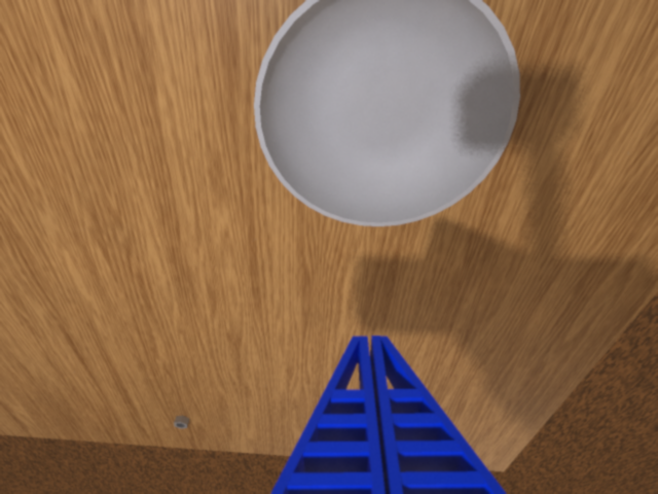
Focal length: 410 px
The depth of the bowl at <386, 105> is 238mm.
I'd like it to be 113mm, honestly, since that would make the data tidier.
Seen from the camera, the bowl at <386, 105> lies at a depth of 238mm.
